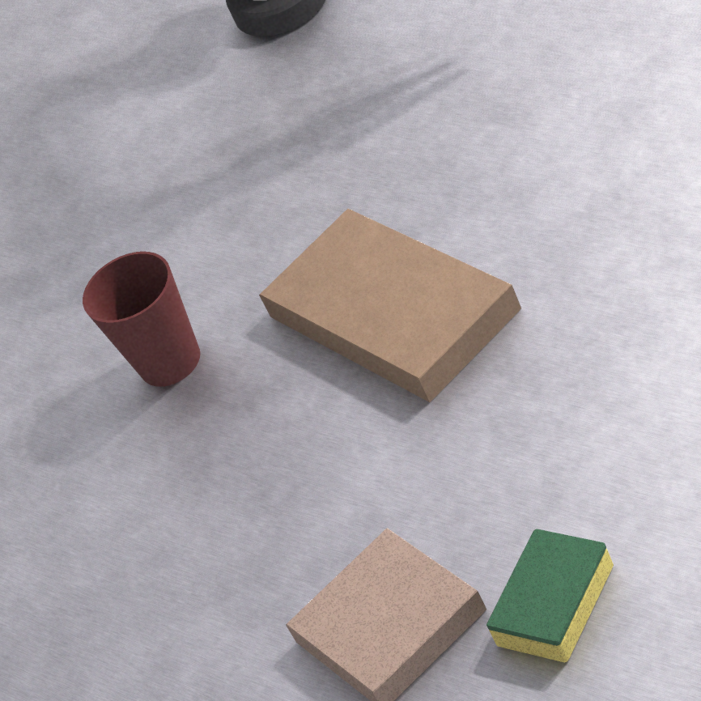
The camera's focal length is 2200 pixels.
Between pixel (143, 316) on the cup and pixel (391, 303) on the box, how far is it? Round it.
0.2 m
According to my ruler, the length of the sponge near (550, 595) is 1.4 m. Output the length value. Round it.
1.4 m can't be right. It looks like about 0.1 m.
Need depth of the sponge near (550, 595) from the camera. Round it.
1.8 m
